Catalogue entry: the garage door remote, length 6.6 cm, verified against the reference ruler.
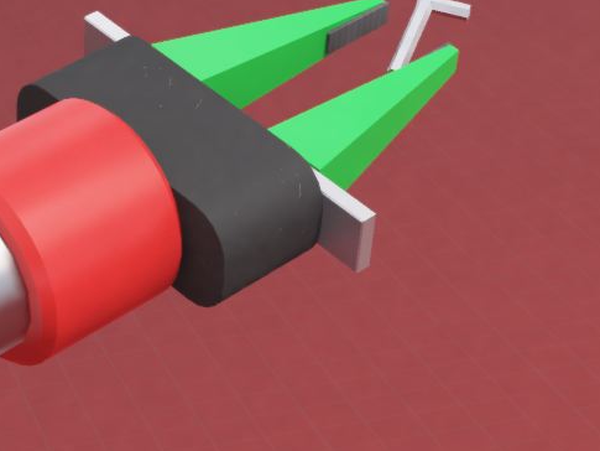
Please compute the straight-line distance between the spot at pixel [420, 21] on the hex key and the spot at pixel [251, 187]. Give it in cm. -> 12.2 cm
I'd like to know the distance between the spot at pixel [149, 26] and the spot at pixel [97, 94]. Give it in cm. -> 134.2 cm
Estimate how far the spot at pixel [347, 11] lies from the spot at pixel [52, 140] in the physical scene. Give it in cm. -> 14.1 cm
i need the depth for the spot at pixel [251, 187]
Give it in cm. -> 67.7 cm
